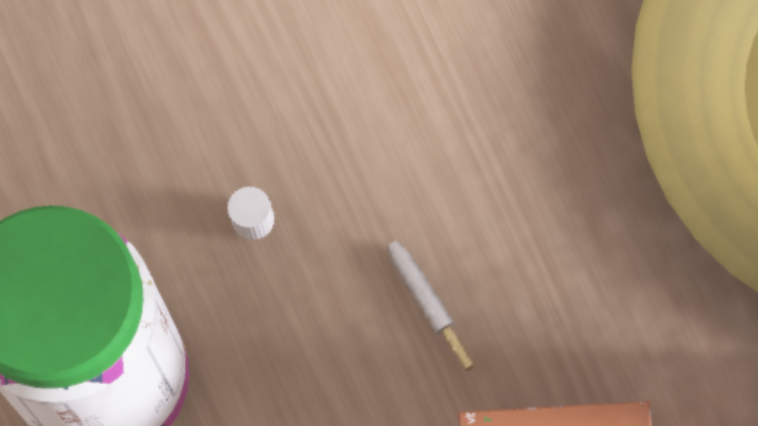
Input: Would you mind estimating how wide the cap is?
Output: Approx. 15 mm
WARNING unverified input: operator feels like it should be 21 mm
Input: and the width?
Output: Approx. 15 mm
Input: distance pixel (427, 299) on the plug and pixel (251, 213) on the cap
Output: Approx. 73 mm
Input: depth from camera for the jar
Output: Approx. 749 mm
